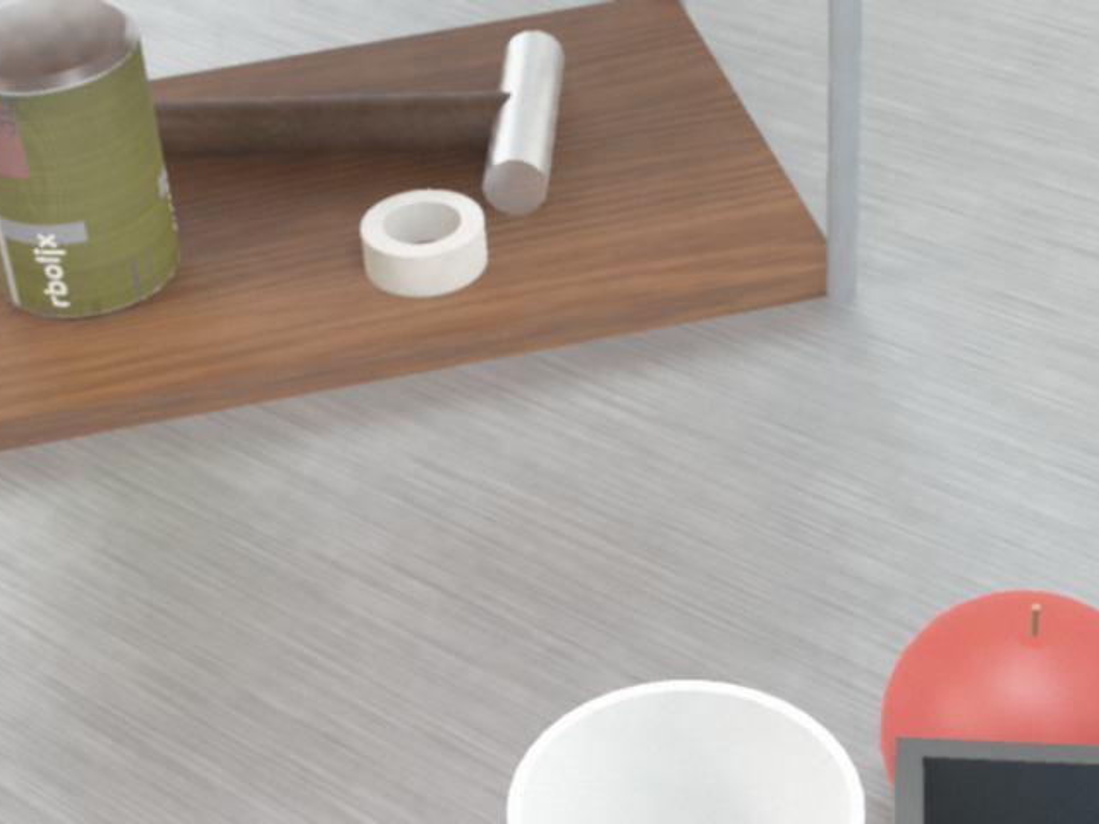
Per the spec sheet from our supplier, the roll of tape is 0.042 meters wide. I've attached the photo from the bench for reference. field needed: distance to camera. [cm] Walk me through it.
Physical size = 4.2 cm, as given
Endpoints: (364, 249), (484, 237)
Size in the image = √((484 - 364)² + (249 - 237)²) = 121 px
Focal length ≈ 2350 px
Depth = focal length · physical size / size in the image = 2350 · 4.2 / 121 = 81.6 cm
